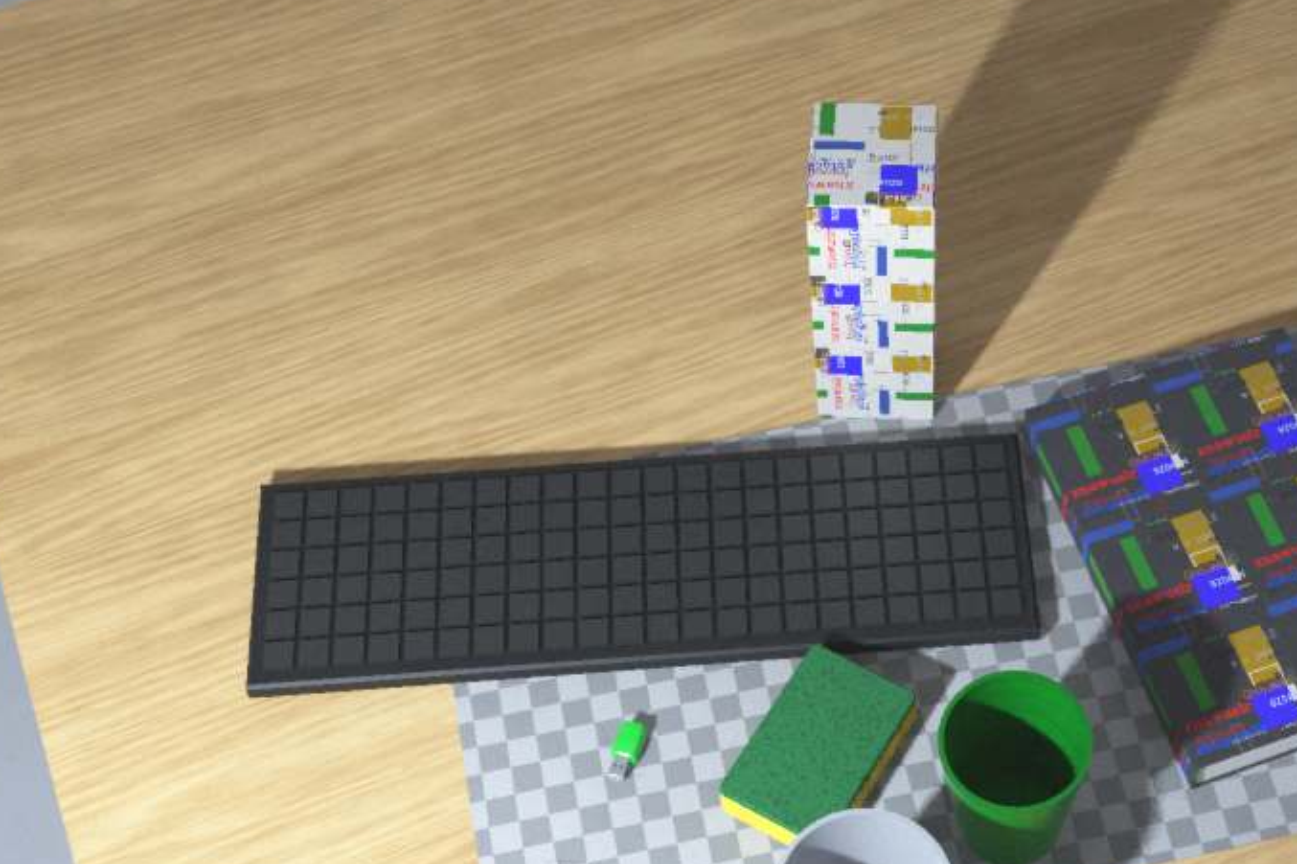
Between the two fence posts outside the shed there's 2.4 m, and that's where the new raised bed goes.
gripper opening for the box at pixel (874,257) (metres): 0.07
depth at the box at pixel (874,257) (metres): 1.43
